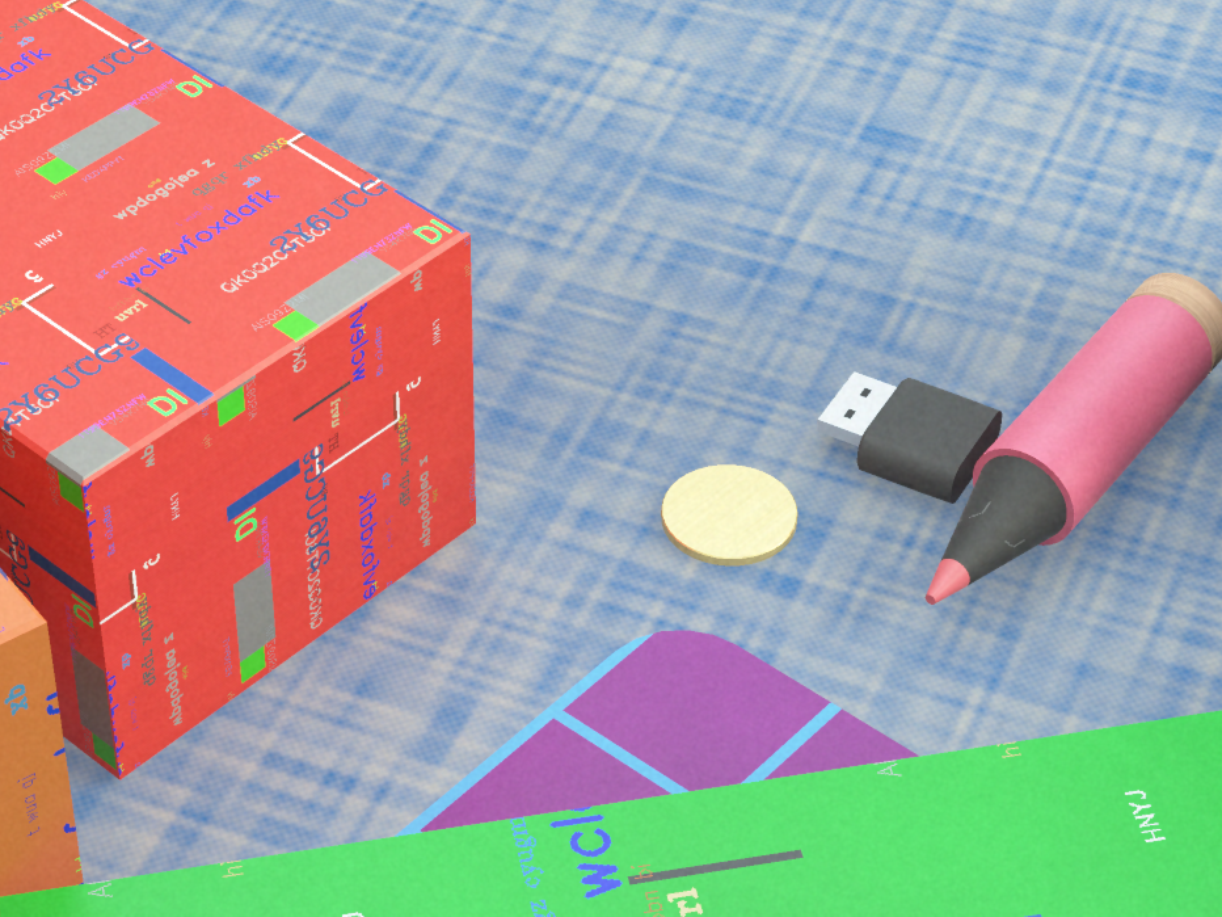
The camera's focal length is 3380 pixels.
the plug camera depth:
56.3 centimetres
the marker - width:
1.9 centimetres
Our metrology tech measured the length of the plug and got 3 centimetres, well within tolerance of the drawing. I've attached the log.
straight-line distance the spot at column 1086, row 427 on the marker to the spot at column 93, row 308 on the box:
17.5 centimetres
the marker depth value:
59.2 centimetres
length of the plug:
3 centimetres
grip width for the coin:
2.4 centimetres
